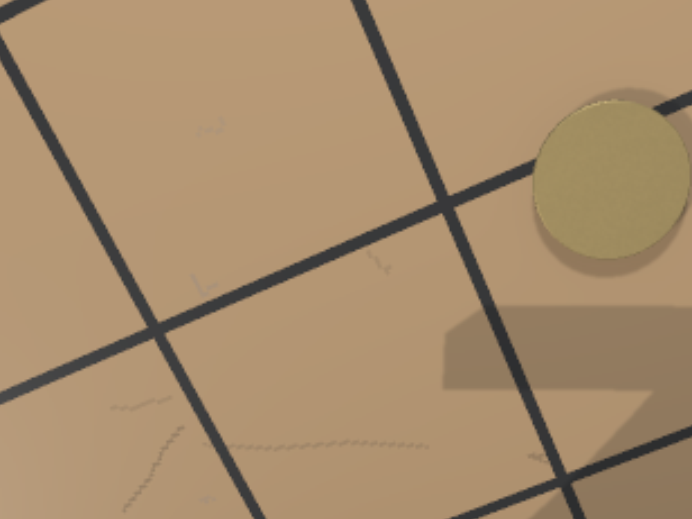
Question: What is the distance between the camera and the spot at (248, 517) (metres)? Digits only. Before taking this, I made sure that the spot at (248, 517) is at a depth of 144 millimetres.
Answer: 0.144

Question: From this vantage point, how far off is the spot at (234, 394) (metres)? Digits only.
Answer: 0.14

